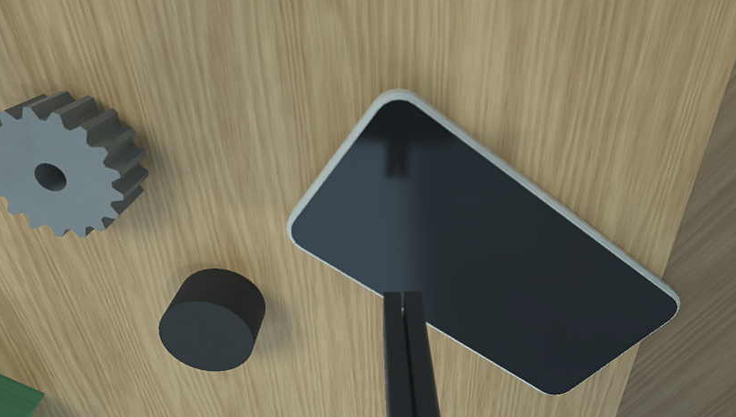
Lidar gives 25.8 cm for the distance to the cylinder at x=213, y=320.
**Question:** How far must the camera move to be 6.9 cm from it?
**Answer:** 18.9 cm

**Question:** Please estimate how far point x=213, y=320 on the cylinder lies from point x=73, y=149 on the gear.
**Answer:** about 11.1 cm

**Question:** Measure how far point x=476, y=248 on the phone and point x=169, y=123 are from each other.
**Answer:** about 17.1 cm

